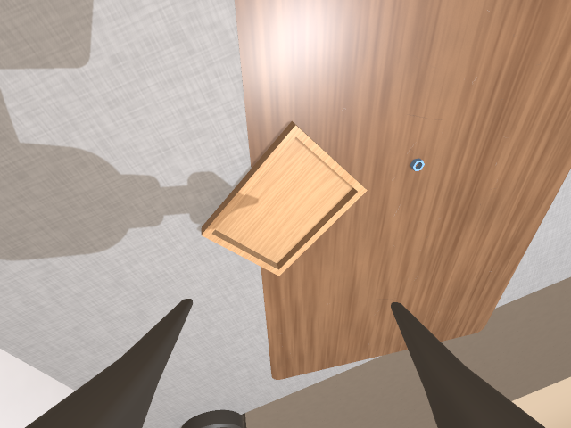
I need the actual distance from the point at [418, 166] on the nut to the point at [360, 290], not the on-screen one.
about 15.5 centimetres
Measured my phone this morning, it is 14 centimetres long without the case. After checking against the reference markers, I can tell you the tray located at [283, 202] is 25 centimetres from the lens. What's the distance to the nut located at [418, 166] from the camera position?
about 26.2 centimetres
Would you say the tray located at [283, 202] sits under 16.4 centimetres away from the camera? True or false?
false
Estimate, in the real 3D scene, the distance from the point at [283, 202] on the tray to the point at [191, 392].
about 29.7 centimetres
